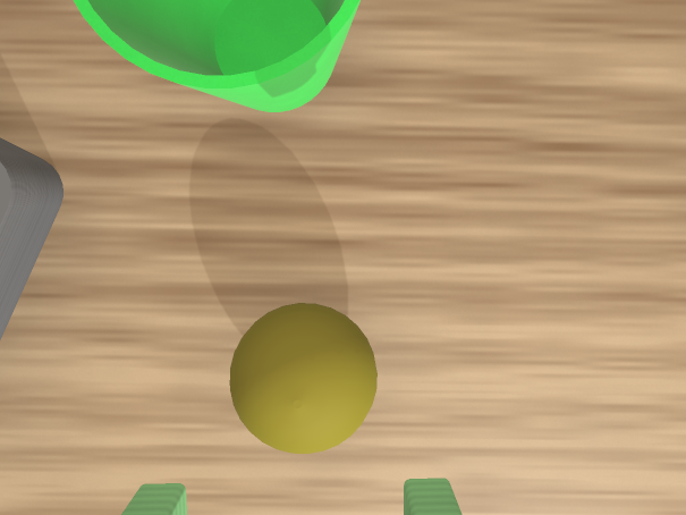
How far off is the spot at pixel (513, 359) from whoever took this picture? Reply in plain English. The camera is separated from the spot at pixel (513, 359) by 9.1 inches.
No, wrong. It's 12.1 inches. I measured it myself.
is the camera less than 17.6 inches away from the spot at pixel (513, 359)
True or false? true
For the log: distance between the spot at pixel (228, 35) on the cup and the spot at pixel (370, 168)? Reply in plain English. Measured in 3D, the distance from the spot at pixel (228, 35) on the cup to the spot at pixel (370, 168) is 4.2 inches.
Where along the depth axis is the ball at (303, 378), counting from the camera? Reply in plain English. Relative to the camera, the ball at (303, 378) sits at a depth of 9.2 inches.
